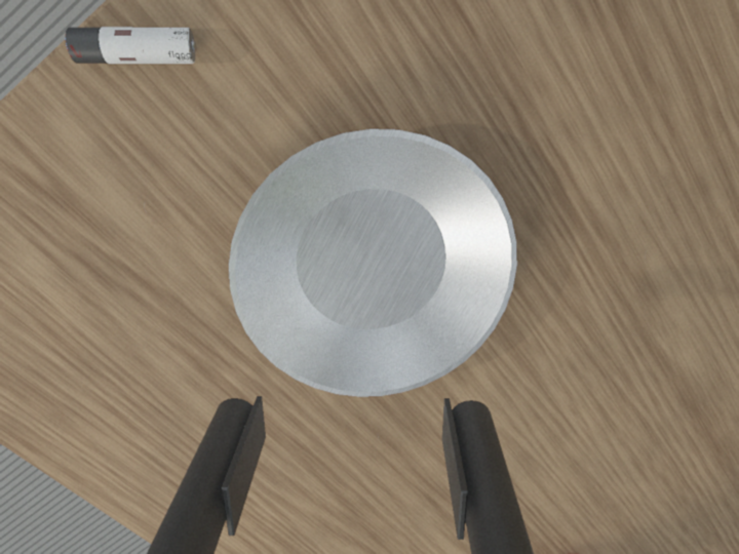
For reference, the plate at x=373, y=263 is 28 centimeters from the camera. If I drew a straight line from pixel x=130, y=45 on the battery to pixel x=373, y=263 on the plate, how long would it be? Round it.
About 15 centimeters
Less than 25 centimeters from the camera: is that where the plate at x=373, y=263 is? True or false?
False
